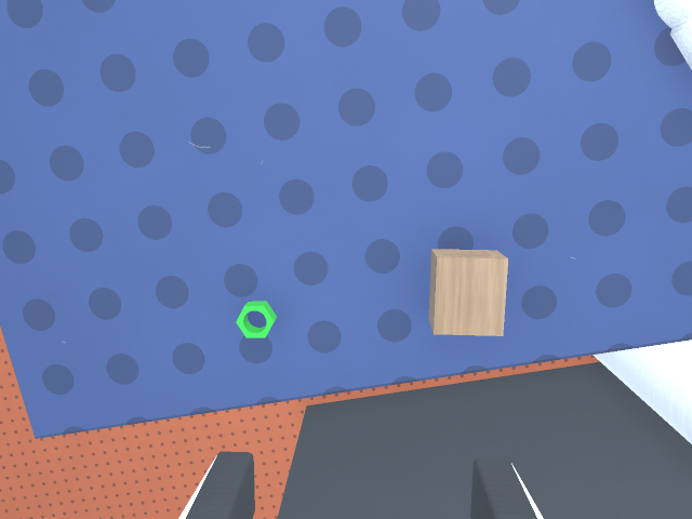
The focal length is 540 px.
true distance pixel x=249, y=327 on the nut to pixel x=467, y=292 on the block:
85 mm
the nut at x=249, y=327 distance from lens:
212 mm
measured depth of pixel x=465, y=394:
815 mm
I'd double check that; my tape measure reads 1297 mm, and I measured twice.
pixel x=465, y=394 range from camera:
1297 mm
